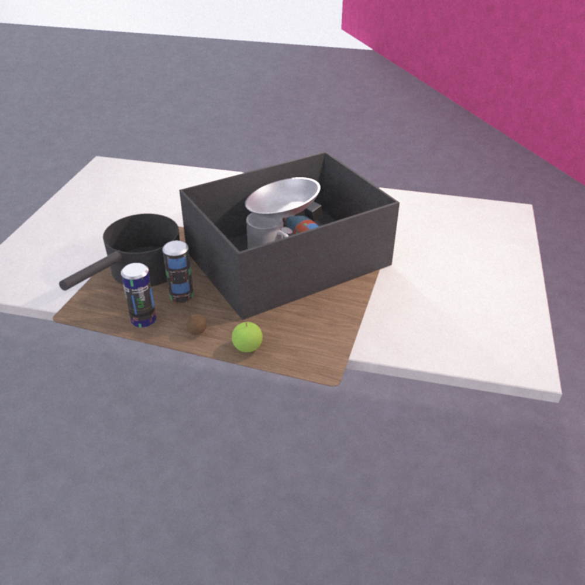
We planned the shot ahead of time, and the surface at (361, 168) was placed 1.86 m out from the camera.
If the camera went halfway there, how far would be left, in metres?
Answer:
0.93
